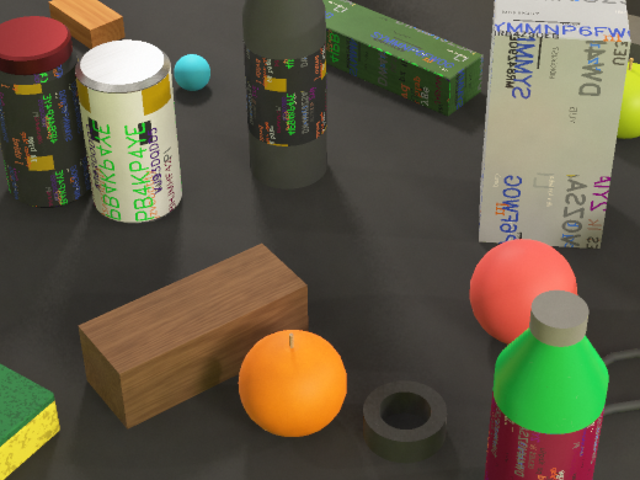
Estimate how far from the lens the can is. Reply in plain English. Its depth is about 38.2 in.
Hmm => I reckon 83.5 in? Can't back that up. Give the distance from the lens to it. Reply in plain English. Around 38.2 in.
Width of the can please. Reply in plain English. 2.5 in or so.
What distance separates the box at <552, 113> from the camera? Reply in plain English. Roughly 36.9 in.
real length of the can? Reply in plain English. About 5.2 in, I think.
